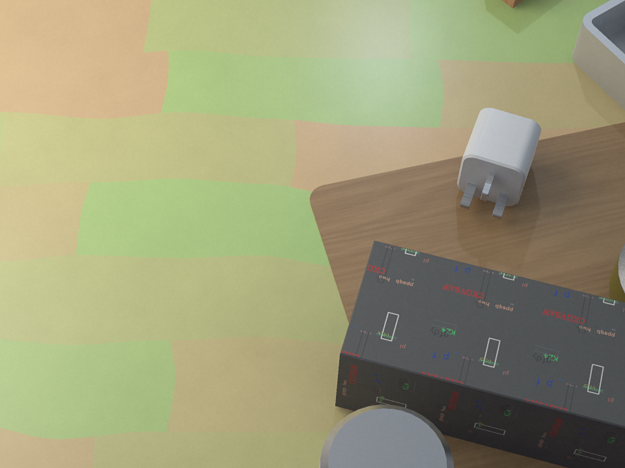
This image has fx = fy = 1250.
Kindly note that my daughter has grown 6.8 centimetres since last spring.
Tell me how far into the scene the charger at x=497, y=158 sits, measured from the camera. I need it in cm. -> 80.8 cm.
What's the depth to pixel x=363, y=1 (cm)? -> 94 cm.
